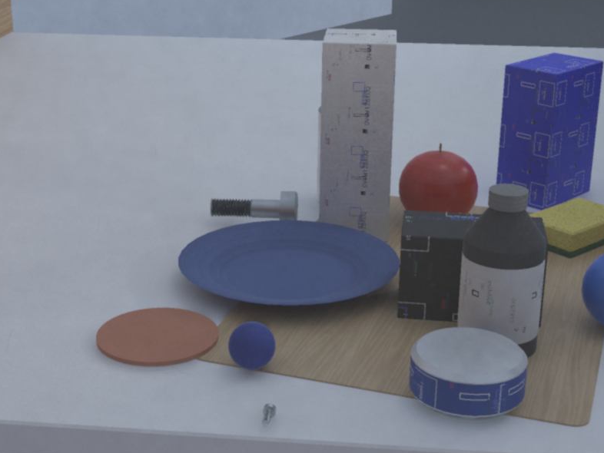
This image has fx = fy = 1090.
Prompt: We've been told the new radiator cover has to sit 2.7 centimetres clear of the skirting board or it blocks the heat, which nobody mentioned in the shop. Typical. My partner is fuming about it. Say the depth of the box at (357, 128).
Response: Approximately 106.1 centimetres.

